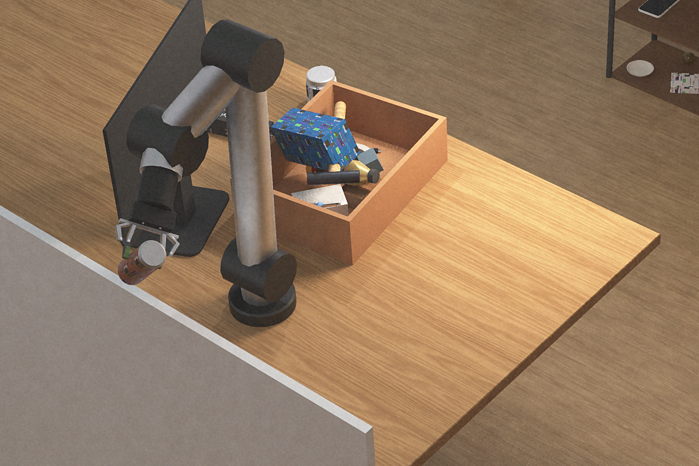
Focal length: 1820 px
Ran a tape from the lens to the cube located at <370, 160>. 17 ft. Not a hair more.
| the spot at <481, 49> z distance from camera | 25.1 ft. |
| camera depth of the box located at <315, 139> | 16.4 ft. |
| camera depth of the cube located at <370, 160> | 17 ft. |
